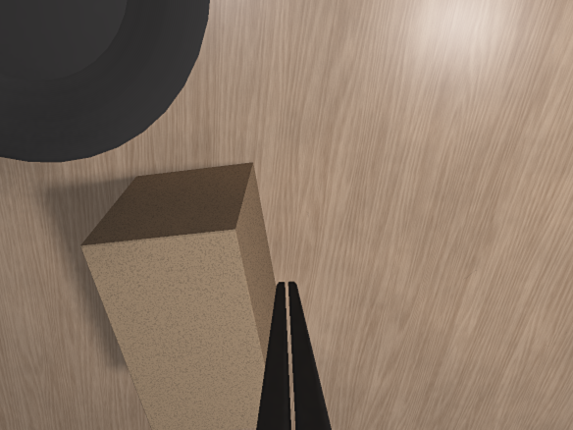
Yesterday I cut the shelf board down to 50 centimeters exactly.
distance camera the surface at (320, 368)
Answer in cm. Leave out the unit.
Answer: 43.1
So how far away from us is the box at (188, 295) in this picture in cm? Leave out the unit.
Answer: 27.5
